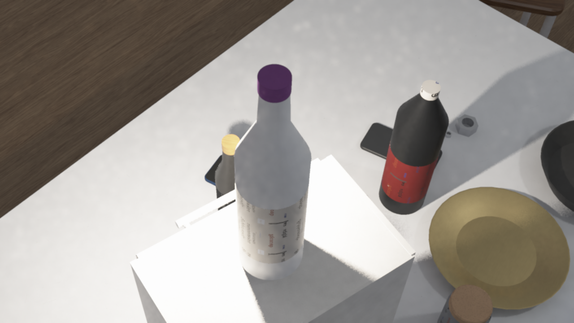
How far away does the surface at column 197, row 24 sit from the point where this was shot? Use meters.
Measured from the camera, the surface at column 197, row 24 is 2.832 meters away.
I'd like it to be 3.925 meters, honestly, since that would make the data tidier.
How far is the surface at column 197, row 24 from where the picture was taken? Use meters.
The z-distance from the camera to the surface at column 197, row 24 is 2.832 meters.
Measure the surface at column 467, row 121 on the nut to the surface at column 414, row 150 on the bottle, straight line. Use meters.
The direct distance between the surface at column 467, row 121 on the nut and the surface at column 414, row 150 on the bottle works out to 0.335 meters.
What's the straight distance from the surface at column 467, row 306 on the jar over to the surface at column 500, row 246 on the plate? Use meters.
The vector from the surface at column 467, row 306 on the jar to the surface at column 500, row 246 on the plate has a length of 0.224 meters.
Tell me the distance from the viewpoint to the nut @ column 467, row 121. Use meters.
The nut @ column 467, row 121 sits 1.549 meters from the camera.
